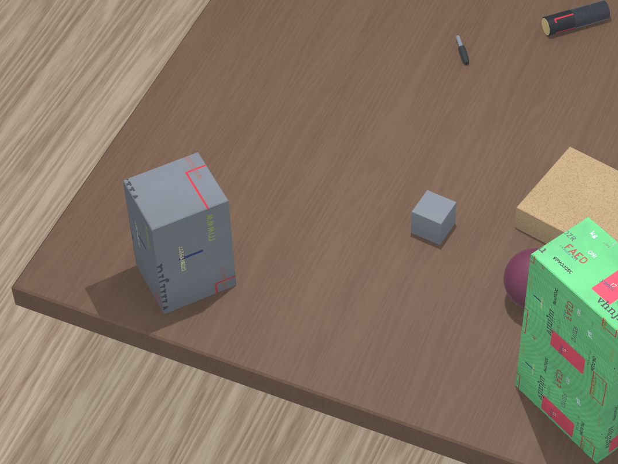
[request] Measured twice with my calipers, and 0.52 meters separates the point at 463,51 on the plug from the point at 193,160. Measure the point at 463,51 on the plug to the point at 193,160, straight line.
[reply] 0.52 meters
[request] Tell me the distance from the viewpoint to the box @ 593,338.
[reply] 1.86 meters
